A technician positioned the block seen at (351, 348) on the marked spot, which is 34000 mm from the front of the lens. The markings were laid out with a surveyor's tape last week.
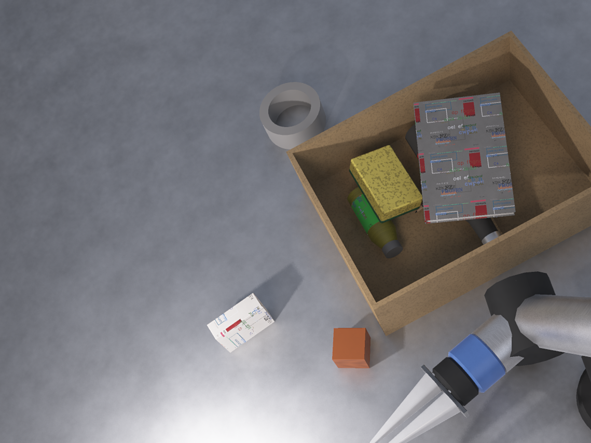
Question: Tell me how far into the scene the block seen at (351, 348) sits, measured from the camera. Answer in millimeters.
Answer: 34000 mm can't be right. It looks like about 1158 mm.

